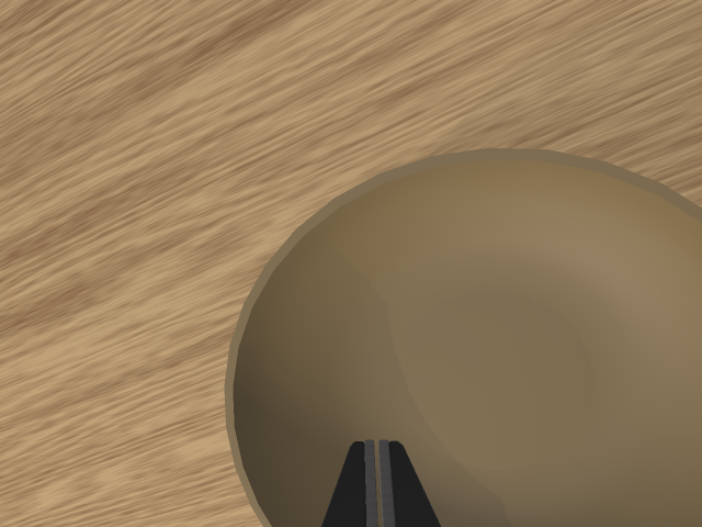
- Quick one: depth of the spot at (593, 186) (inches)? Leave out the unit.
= 6.6
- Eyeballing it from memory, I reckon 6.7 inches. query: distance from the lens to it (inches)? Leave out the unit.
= 6.6
